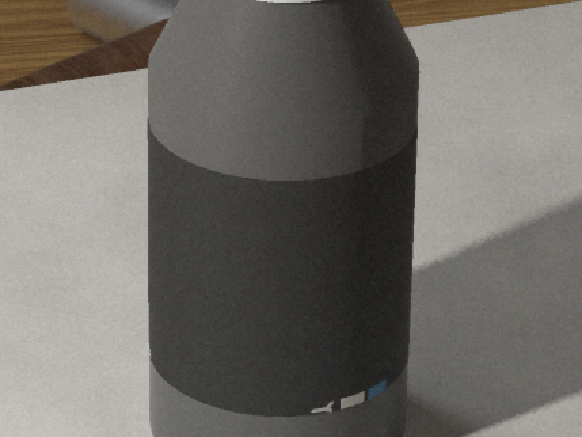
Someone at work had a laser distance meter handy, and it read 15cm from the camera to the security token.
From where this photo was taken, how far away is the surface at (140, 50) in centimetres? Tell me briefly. Depth: 117.2cm.
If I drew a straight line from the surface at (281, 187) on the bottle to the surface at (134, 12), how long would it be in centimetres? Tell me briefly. Roughly 66.7cm.
